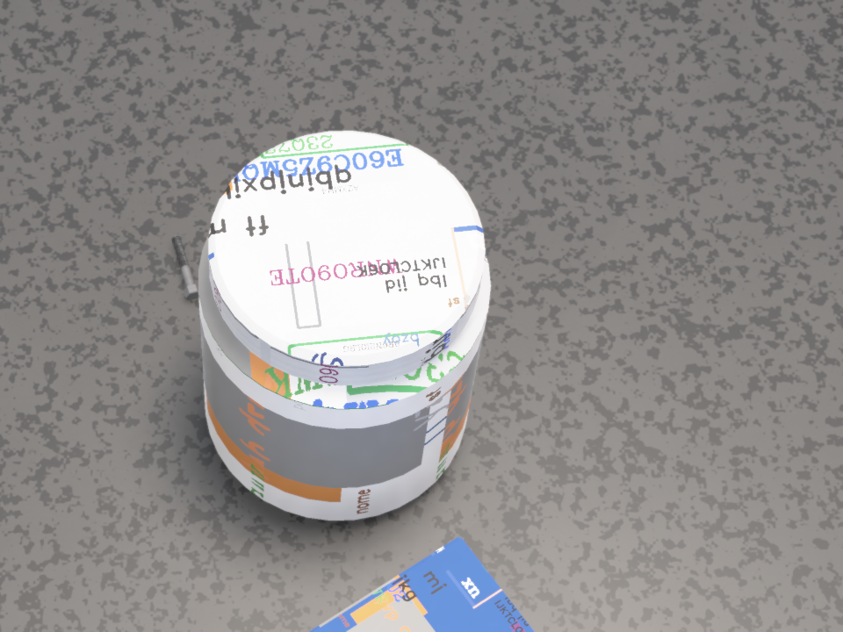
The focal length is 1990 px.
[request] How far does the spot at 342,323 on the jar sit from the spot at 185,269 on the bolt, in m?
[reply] ~0.129 m.
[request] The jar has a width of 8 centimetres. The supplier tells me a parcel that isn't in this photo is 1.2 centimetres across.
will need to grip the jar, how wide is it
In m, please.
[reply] 0.08 m.
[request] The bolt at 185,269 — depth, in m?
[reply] ~0.661 m.
